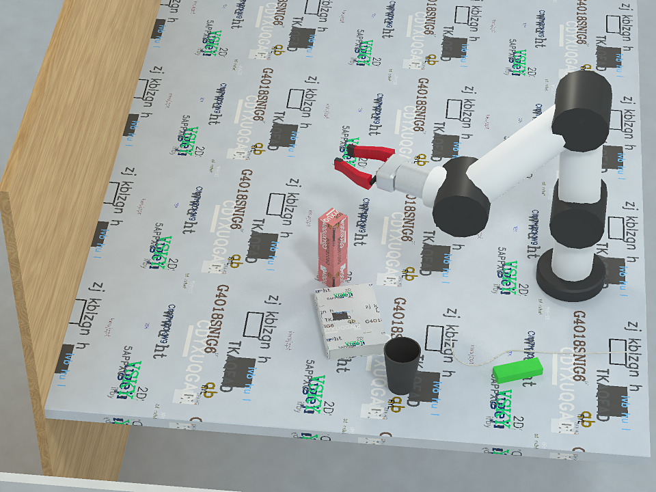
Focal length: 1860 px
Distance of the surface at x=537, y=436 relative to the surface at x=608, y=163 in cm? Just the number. 84
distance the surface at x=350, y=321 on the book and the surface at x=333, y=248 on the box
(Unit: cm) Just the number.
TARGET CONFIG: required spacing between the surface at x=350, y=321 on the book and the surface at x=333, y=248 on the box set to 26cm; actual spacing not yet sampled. 16
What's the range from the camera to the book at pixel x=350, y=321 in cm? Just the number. 377
